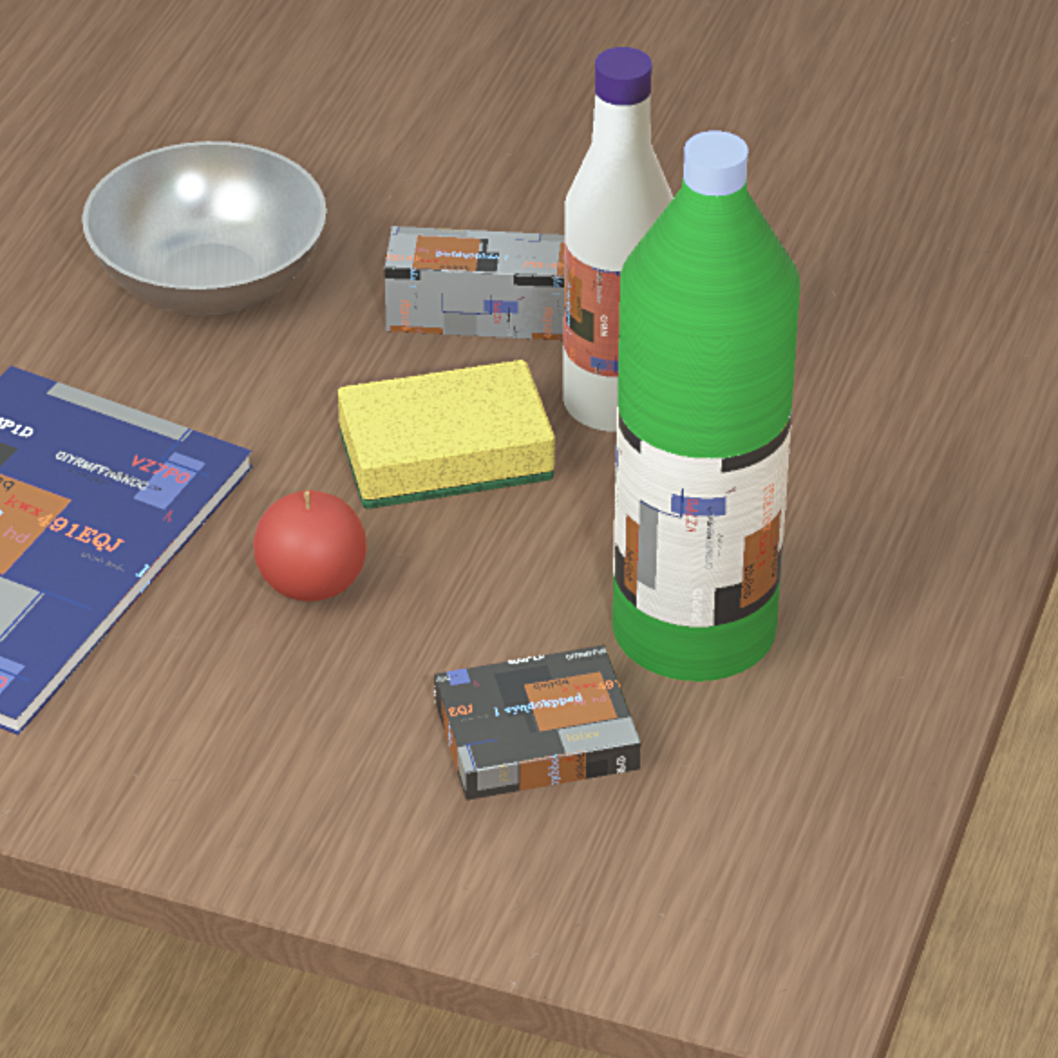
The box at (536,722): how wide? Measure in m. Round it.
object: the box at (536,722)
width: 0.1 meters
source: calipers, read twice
0.1 meters.
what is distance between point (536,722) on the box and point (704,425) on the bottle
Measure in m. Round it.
0.2 meters.
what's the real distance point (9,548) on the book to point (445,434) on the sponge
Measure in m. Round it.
0.3 meters.
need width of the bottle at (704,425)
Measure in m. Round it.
0.1 meters.
